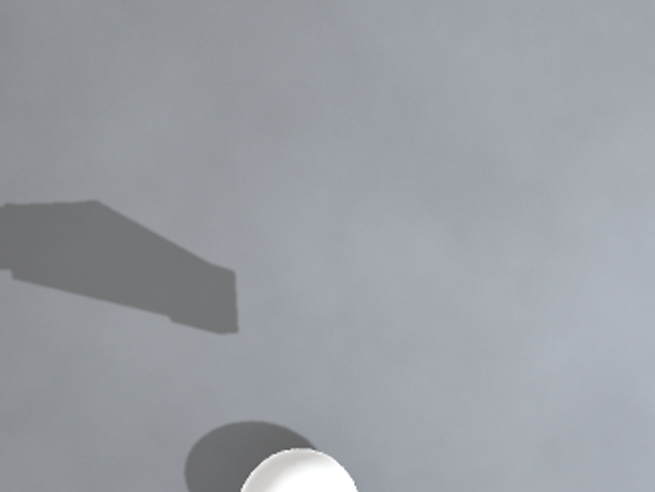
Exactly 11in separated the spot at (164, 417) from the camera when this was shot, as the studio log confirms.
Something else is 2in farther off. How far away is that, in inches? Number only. 13
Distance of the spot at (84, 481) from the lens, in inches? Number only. 11
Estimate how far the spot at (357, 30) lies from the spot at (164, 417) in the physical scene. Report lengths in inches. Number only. 7.8
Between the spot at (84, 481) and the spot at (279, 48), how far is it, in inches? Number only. 8.6
